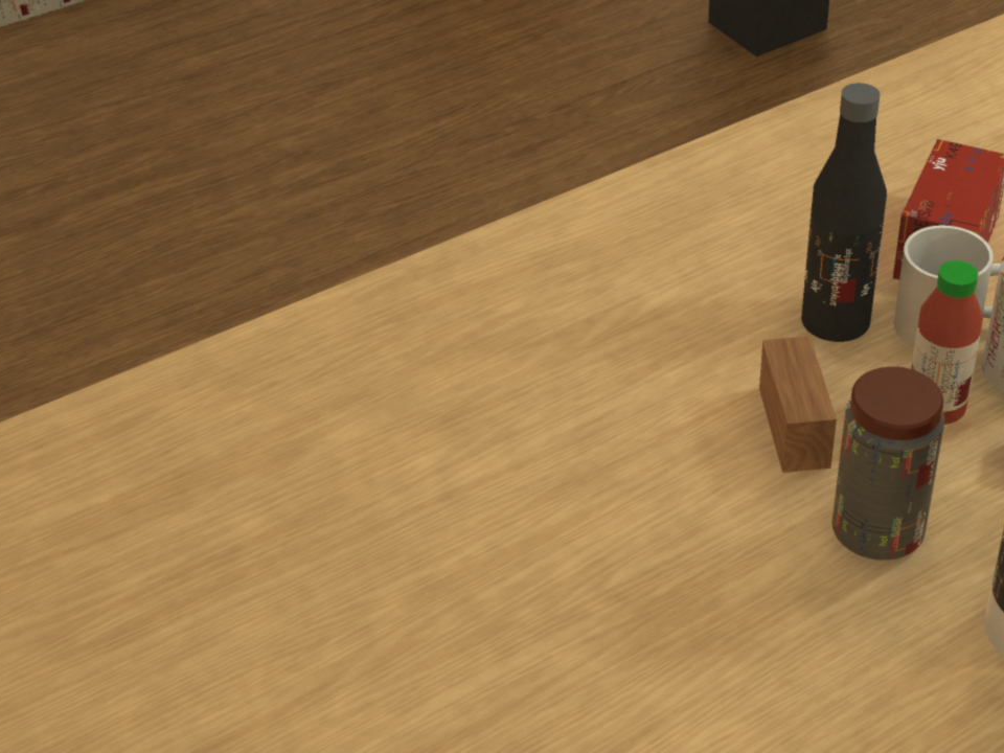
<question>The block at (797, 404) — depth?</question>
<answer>4.5 feet.</answer>
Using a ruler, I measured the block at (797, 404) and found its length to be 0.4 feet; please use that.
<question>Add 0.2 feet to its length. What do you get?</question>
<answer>It works out to 0.6 feet.</answer>
